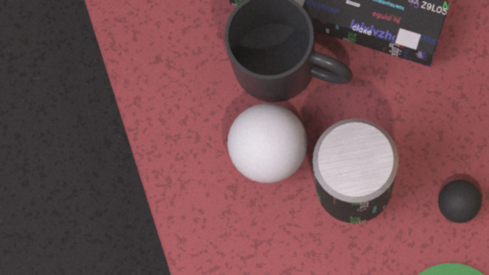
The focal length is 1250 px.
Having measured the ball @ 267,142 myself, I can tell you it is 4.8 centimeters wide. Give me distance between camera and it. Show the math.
Real size = 4.8 cm (from the question)
Opposite edges: (228, 143), (306, 143)
Size in the image = 306 - 228 = 78 px
Depth = focal length * real size / size in the image = 1250 * 4.8 / 78 = 76.9 cm
